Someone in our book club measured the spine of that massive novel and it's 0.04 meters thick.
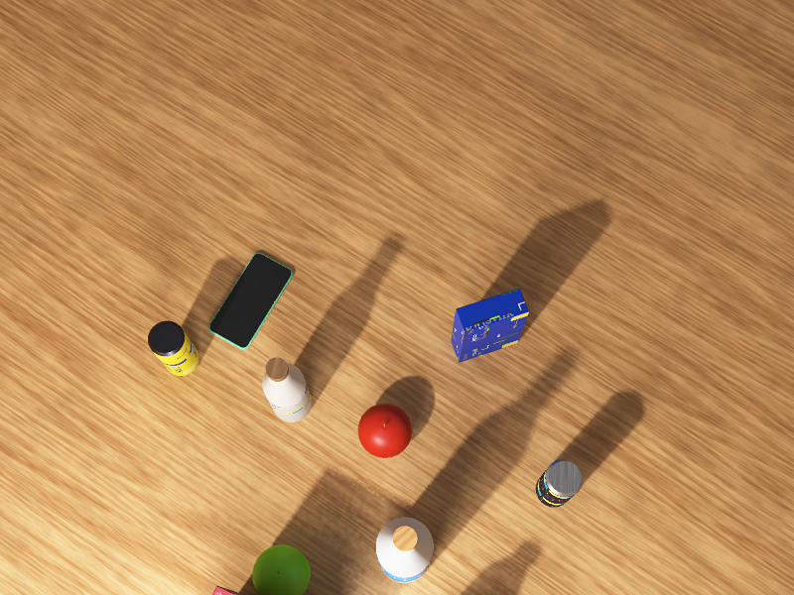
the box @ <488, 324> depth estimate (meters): 1.62
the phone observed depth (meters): 1.81
